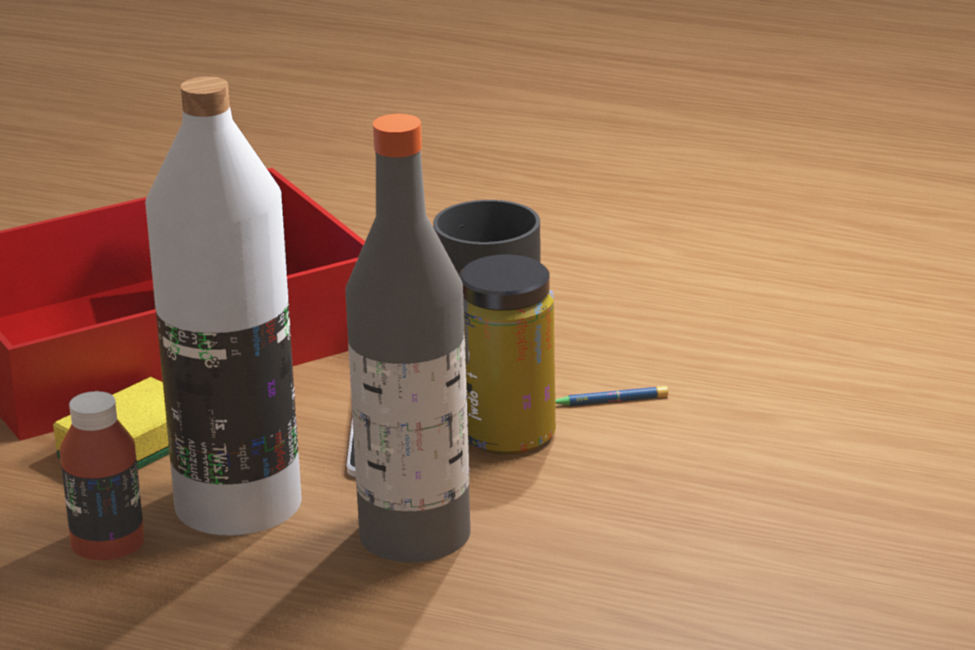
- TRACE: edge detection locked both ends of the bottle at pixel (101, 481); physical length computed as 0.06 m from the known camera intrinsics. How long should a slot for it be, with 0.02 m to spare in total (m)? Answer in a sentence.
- That comes to 0.08 m.
